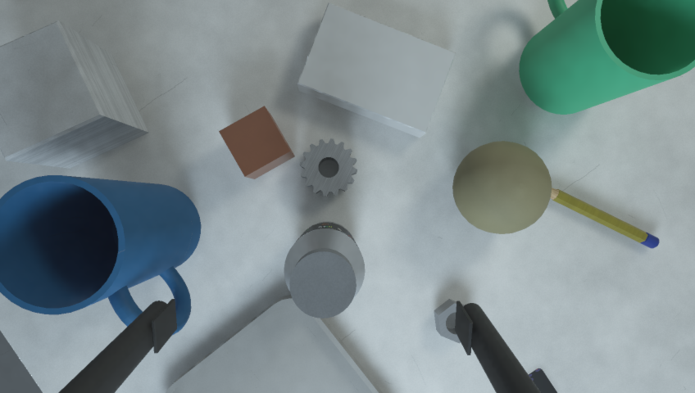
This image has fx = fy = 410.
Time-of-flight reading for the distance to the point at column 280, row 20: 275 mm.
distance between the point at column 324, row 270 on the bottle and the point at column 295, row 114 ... 142 mm
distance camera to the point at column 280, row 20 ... 275 mm
